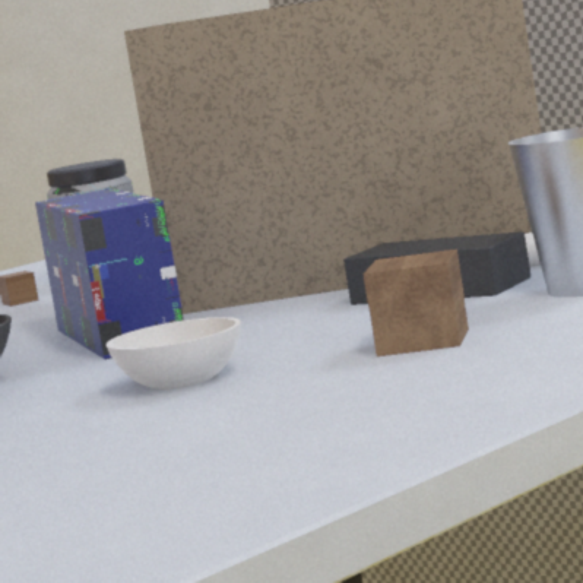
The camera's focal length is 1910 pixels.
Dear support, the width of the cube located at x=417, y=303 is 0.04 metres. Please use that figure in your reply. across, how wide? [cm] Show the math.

Actual size ≈ 4.0 cm (as stated)
Answer: 4.0 cm
